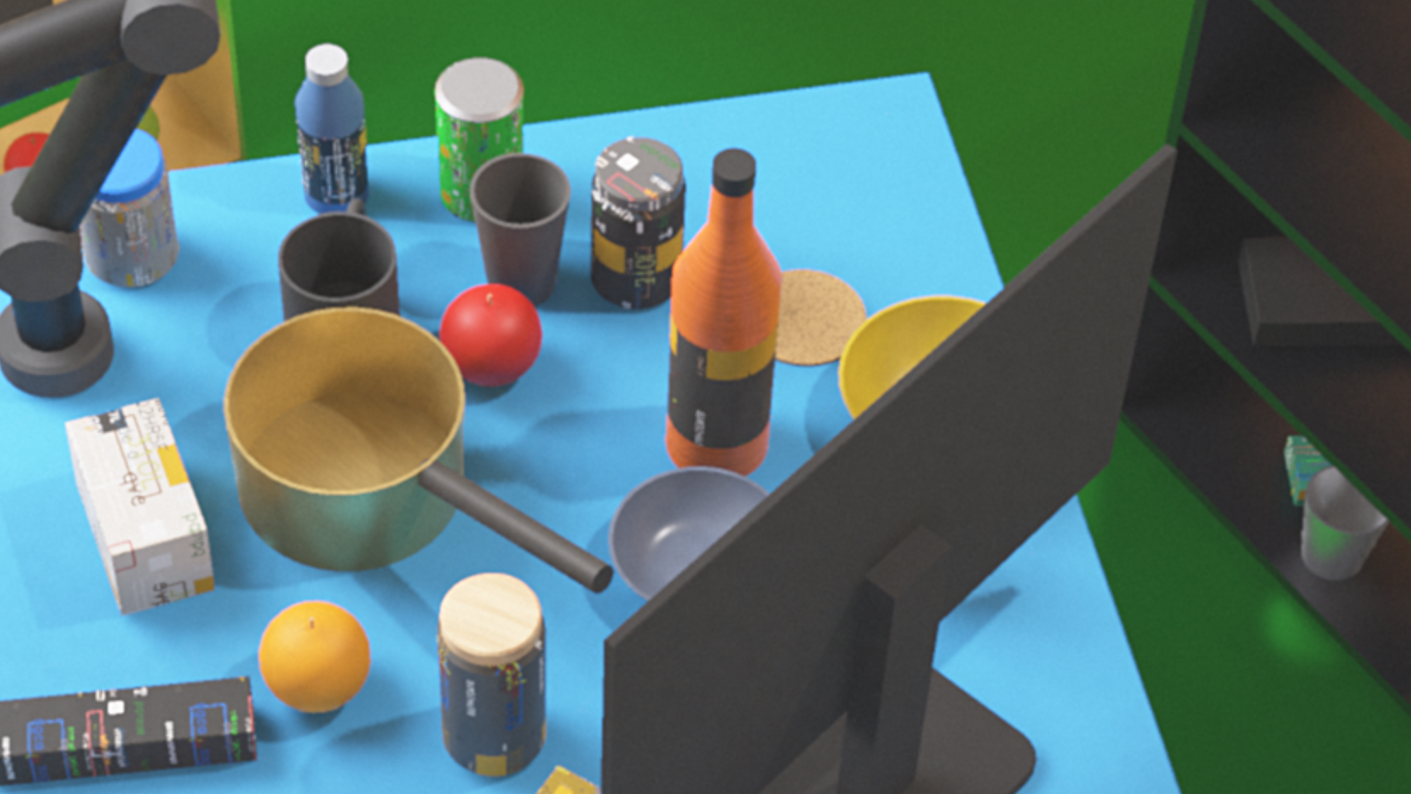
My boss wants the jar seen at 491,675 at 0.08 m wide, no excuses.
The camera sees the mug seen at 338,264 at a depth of 2.53 m.
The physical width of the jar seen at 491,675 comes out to 0.07 m.
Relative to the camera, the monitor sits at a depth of 2.05 m.
